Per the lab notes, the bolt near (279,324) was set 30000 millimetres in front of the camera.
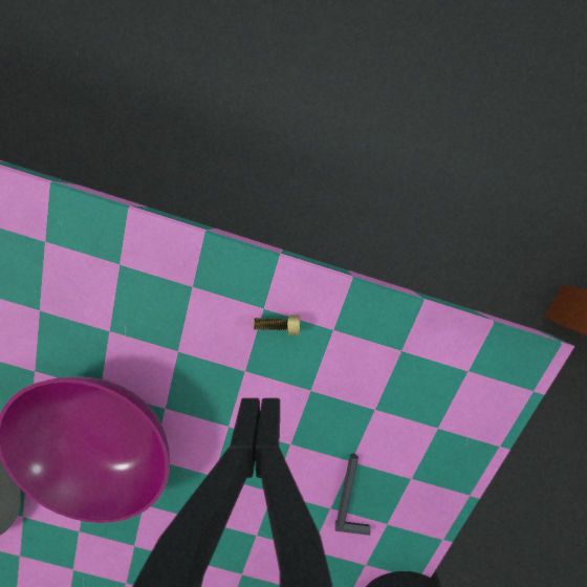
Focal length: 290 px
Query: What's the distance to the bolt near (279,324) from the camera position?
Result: That 30000 millimetres doesn't fit this picture. I'd estimate 220 millimetres.
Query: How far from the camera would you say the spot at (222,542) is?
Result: 294 millimetres
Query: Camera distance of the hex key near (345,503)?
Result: 267 millimetres
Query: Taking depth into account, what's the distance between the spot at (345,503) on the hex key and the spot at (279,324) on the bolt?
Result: 187 millimetres
